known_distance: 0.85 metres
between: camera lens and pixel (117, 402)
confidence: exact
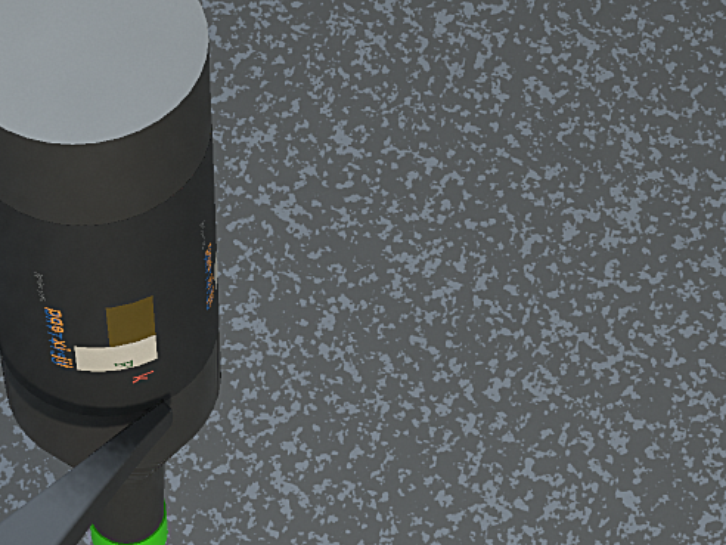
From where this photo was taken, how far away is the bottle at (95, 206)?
Depth: 0.758 metres.
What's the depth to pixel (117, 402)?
The answer is 0.85 metres.
